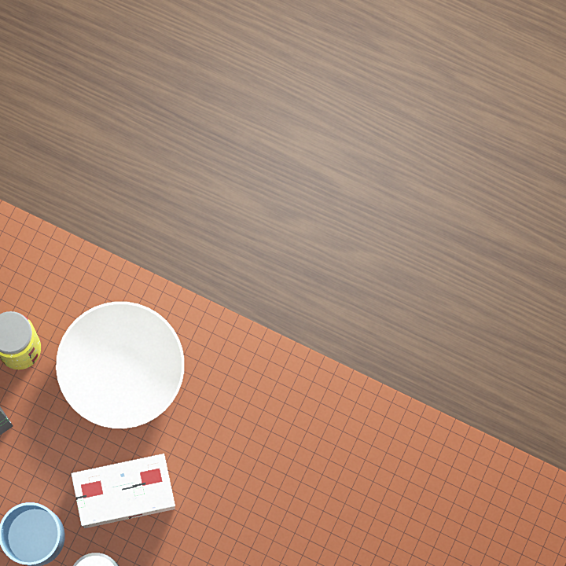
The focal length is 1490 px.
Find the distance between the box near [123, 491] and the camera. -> Around 196 centimetres
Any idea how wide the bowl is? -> Around 17 centimetres
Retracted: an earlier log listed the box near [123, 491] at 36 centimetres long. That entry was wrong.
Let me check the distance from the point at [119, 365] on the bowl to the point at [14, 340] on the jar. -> Around 18 centimetres
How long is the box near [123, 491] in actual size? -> Around 12 centimetres
